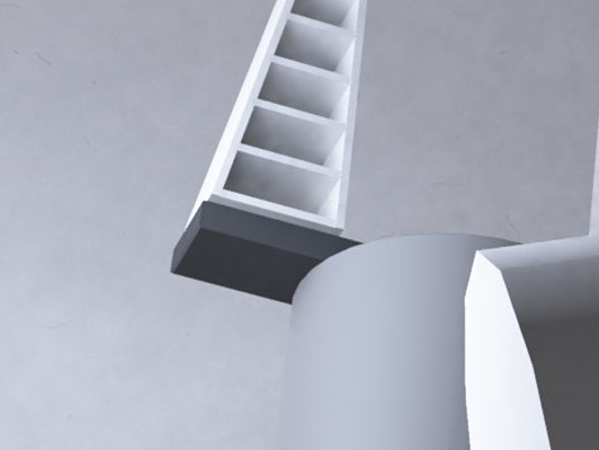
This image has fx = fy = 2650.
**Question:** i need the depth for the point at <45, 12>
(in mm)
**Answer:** 759 millimeters

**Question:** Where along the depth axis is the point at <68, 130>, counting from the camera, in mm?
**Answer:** 737 millimeters

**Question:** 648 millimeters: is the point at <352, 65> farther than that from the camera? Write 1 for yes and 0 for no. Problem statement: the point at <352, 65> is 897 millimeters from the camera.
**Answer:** 1

